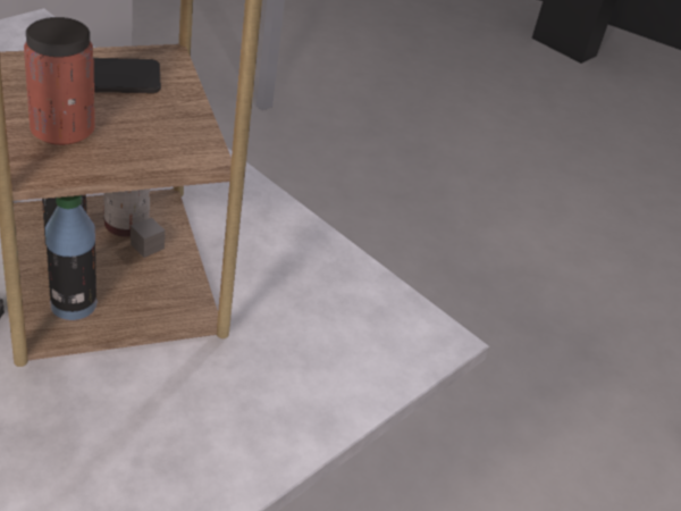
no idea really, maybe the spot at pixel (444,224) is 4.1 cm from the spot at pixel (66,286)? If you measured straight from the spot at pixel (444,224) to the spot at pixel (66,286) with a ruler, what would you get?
Approximately 179.1 cm.
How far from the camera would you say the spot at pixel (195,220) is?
Looks like 140.4 cm.
